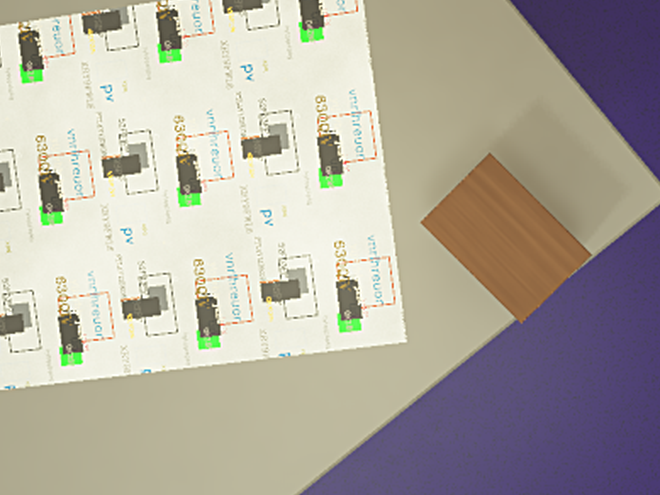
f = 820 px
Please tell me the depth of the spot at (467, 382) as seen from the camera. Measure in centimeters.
The depth is 112.1 centimetres.
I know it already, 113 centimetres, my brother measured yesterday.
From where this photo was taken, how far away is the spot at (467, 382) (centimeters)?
It's 113 centimetres.
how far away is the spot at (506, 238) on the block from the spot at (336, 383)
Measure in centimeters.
I get 14.2 centimetres.
